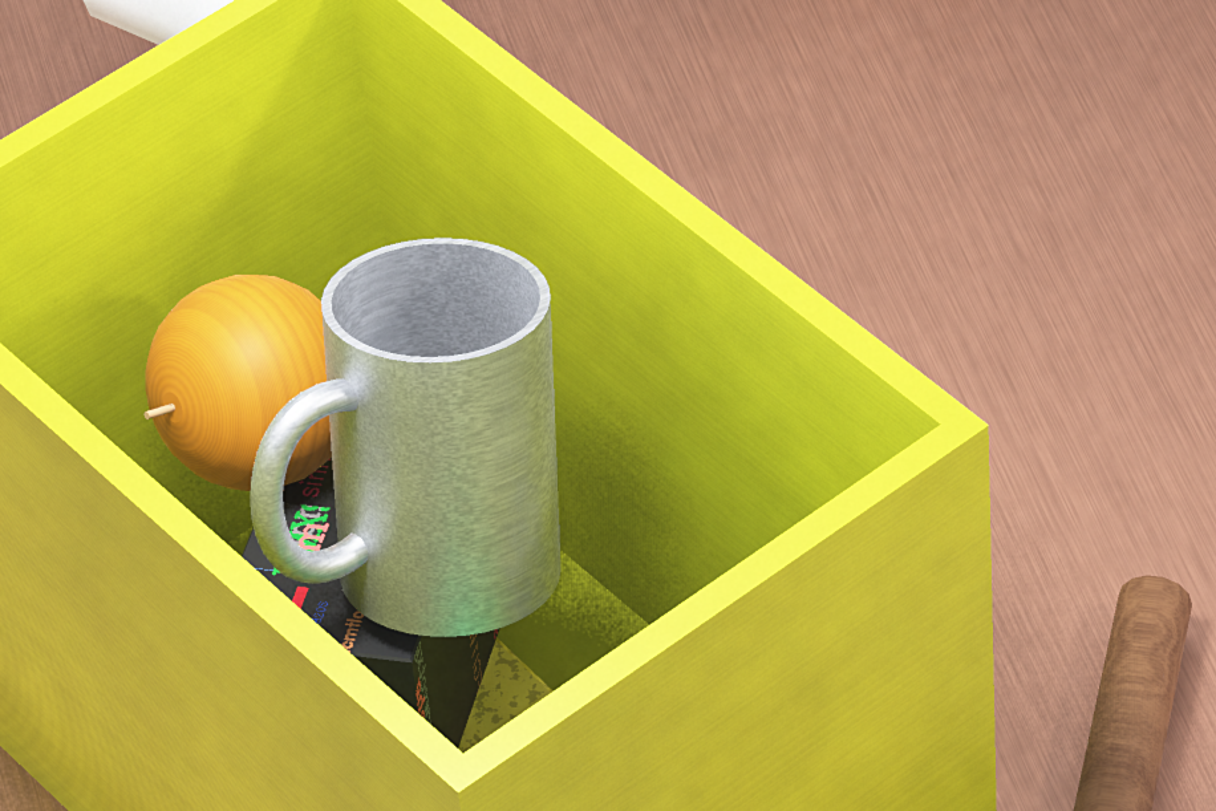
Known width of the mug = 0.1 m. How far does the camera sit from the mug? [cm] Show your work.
Real span = 10.0 cm (your figure)
Edge pixels: (260, 444), (555, 433)
Apparent span = √((555 − 260)² + (444 − 433)²) = 295 px
Focal length ≈ 5330 px
Depth = focal length × real span / apparent span = 5330 × 10.0 / 295 = 180.7 cm
